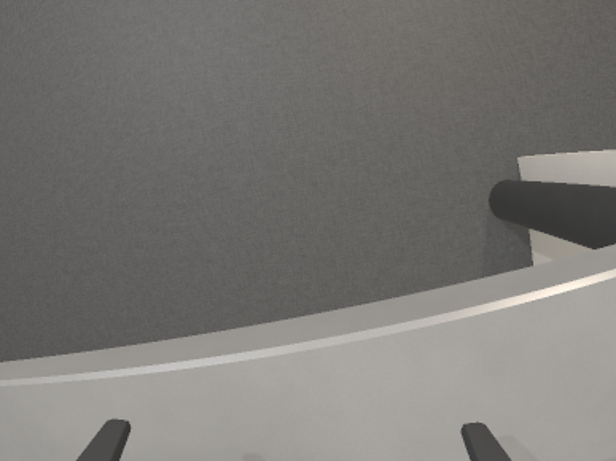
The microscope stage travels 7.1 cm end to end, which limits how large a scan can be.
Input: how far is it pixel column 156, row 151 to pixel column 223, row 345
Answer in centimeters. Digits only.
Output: 86
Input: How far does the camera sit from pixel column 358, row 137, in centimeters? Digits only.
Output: 87.1
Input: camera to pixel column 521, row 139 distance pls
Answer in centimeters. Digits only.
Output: 84.1
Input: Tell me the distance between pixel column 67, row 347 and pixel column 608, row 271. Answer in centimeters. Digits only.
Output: 119.9
